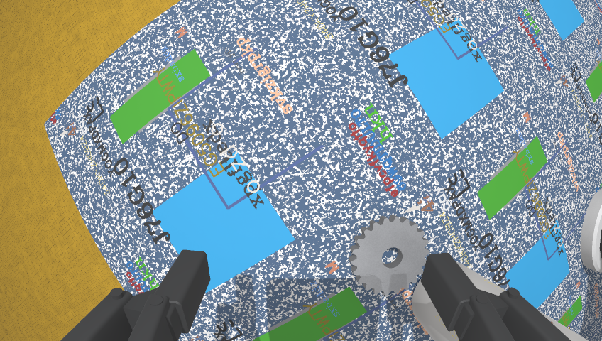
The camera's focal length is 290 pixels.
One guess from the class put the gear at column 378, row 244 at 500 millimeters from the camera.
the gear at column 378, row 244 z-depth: 176 millimeters
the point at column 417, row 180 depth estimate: 185 millimeters
